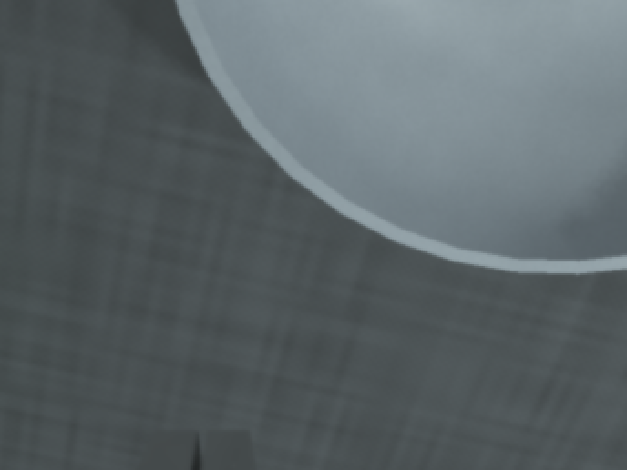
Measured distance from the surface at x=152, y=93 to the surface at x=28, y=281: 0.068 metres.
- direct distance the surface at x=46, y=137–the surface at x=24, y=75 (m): 0.017
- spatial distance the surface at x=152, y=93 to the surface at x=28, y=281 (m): 0.068
